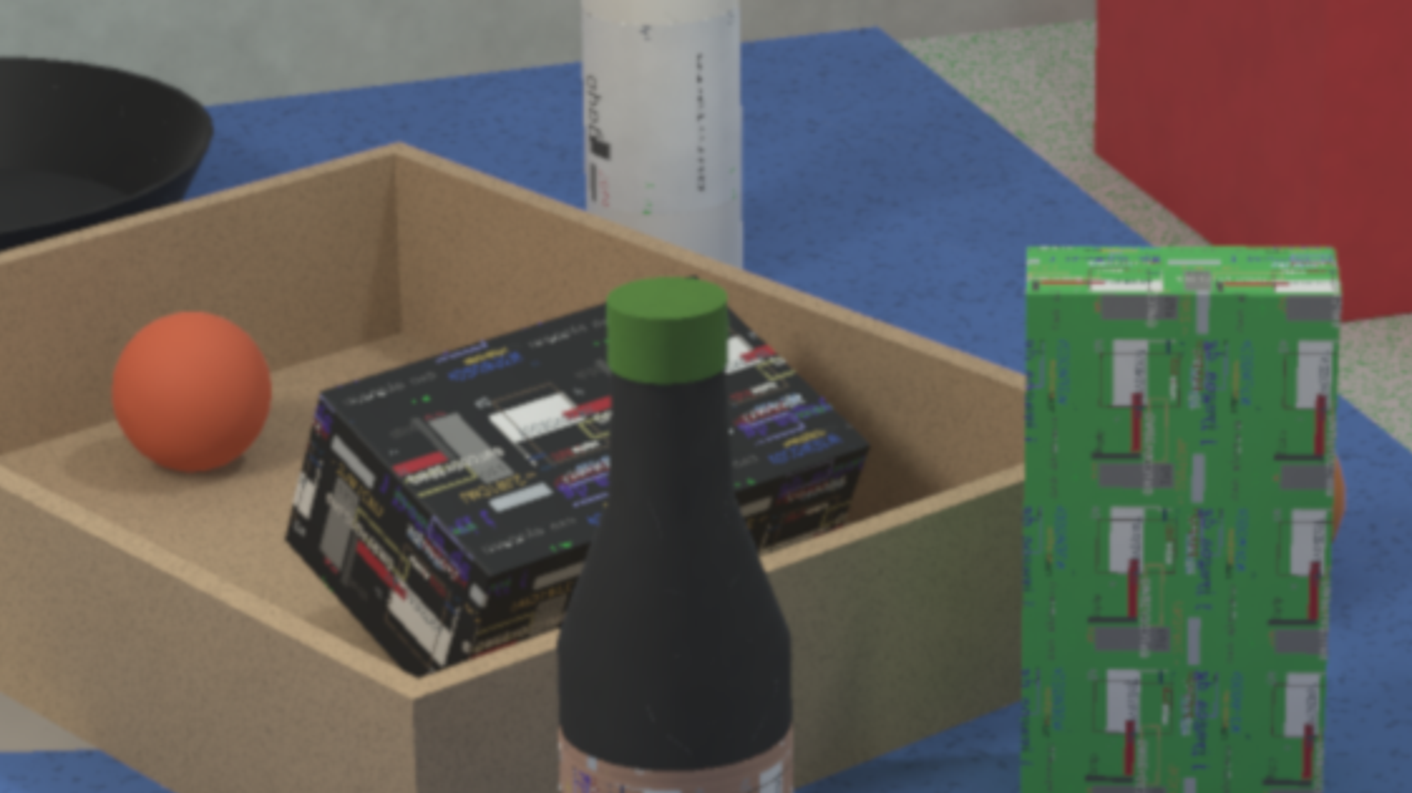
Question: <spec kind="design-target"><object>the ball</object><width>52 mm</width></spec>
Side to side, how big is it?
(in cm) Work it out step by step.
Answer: Depth ≈ 166.8 cm
Edge pixels: (112, 391), (270, 391)
Size in pixels = 270 - 112 = 158 px
Focal length ≈ 4740 px
Actual size = depth × size in pixels / focal length = 166.8 × 158 / 4740 = 5.6 cm
